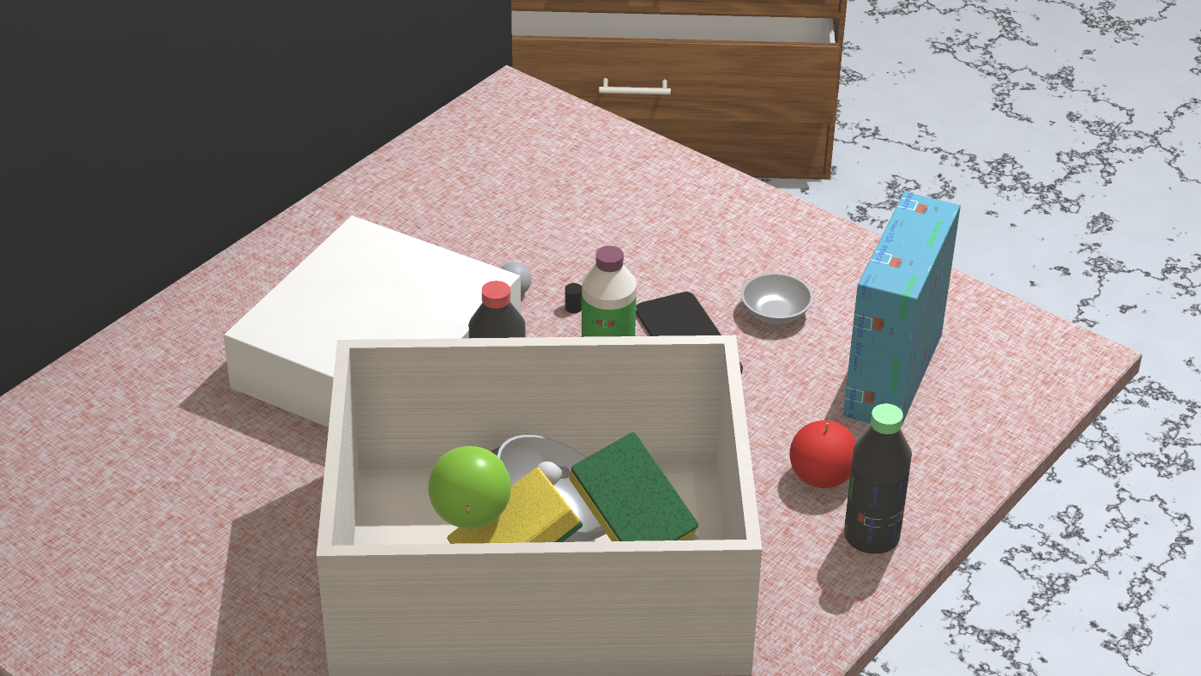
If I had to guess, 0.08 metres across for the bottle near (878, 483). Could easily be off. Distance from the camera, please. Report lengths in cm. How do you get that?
Real size ~ 5.7 cm
Edge pixels: (850, 474), (907, 482)
Apparent size = sqrt((907 - 850)**2 + (482 - 474)**2) = 58 px
Focal length ~ 2170 px
Depth = focal length * real size / apparent size = 2170 * 5.7 / 58 = 213.3 cm
